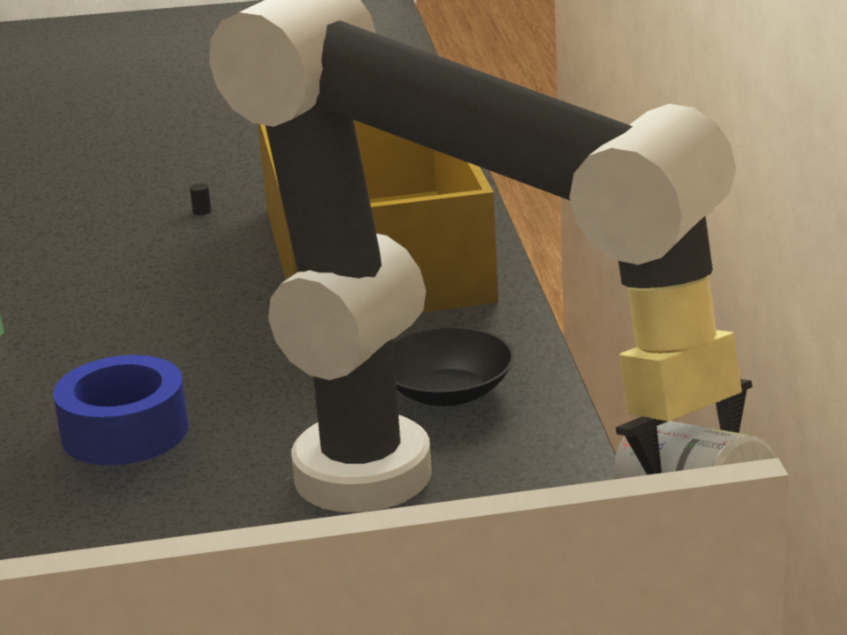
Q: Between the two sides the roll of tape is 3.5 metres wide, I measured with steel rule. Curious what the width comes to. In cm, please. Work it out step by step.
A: 3.5 metres can't be right, so I'll go by the picture.
Distance ≈ 157.5 cm
Endpoints: (57, 419), (184, 401)
Span in pixels = √((184 − 57)² + (419 − 401)²) = 128 px
Focal length ≈ 1820 px
Real span = distance × span in pixels / focal length = 157.5 × 128 / 1820 = 11.1 cm
